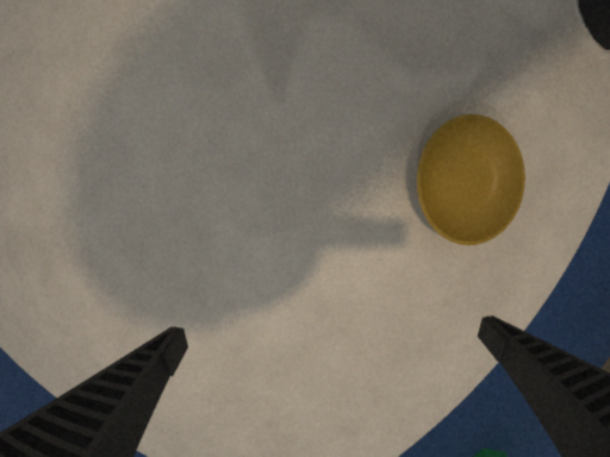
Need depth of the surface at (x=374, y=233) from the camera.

24.3 cm

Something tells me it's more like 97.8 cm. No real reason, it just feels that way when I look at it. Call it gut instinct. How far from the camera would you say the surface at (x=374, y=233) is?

24.3 cm

